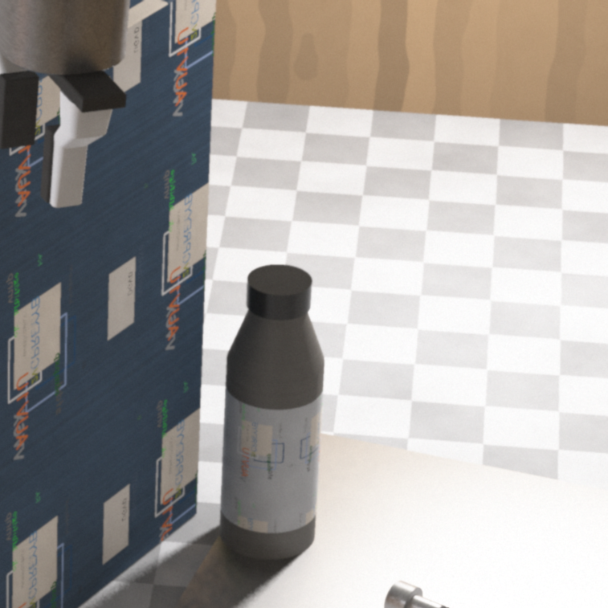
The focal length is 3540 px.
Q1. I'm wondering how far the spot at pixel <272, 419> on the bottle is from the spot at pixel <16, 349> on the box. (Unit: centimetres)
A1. Roughly 17 cm.

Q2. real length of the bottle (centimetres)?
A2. Roughly 14 cm.

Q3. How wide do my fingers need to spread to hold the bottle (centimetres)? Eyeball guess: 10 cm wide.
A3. Roughly 5 cm.

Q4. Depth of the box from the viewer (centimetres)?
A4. Roughly 152 cm.

